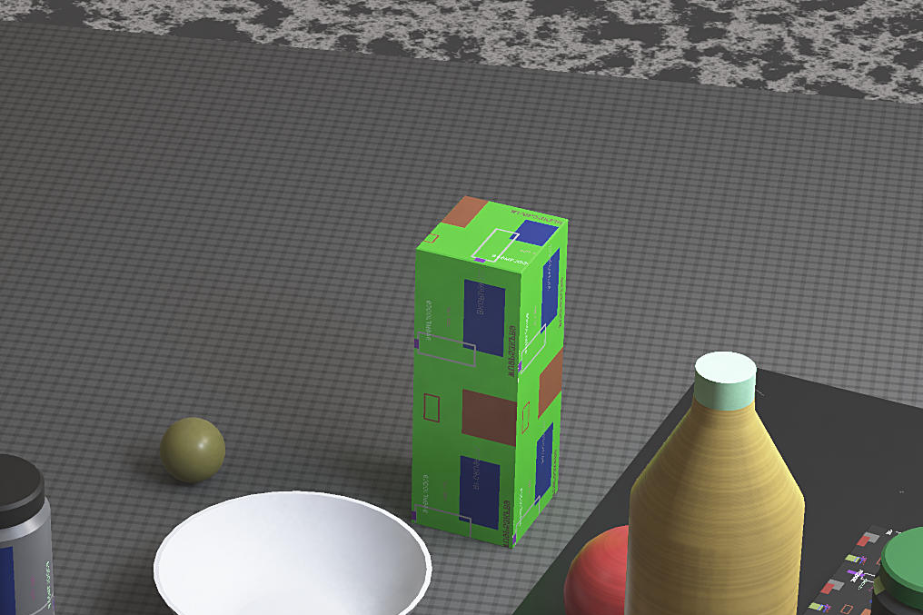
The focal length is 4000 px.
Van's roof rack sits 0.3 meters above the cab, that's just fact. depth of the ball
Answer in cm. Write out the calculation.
Physical span ≈ 3.9 cm
Endpoints: (169, 473), (215, 427)
Span in pixels = √((215 - 169)² + (473 - 427)²) = 65 px
Depth = focal length × physical span / span in pixels = 4000 × 3.9 / 65 = 240.0 cm
